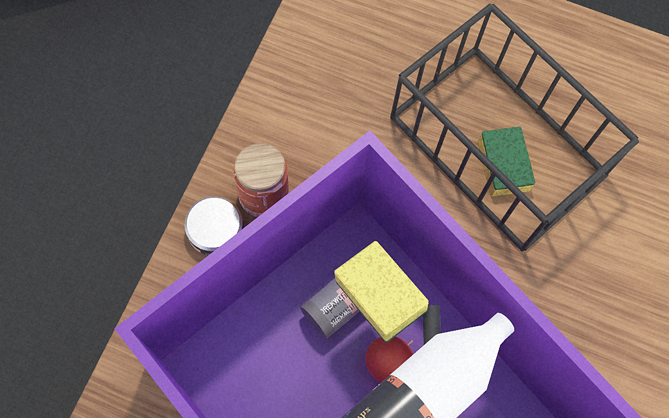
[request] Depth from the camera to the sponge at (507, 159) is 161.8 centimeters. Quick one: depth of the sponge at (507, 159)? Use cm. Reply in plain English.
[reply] 161.8cm.
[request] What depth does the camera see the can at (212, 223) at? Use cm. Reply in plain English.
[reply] That's 155.3cm.
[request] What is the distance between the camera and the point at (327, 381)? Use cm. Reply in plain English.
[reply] Depth: 150.1cm.
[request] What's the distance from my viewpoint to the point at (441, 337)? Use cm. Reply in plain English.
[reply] 126.7cm.
